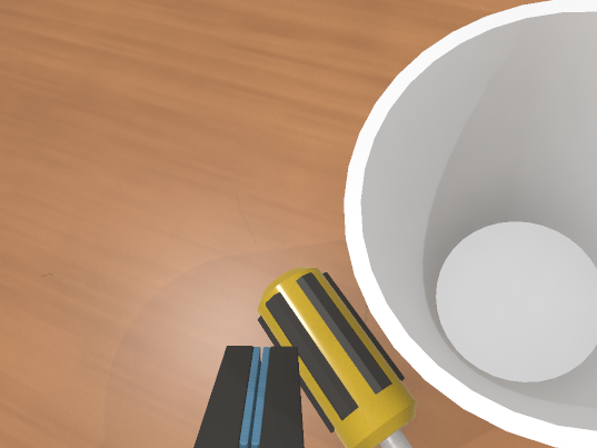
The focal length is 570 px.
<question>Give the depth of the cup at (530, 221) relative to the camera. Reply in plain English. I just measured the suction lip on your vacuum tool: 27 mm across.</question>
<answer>The camera is 171 mm from the cup at (530, 221).</answer>
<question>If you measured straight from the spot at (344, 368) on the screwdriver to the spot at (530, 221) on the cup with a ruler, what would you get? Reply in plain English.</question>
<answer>Approximately 74 mm.</answer>
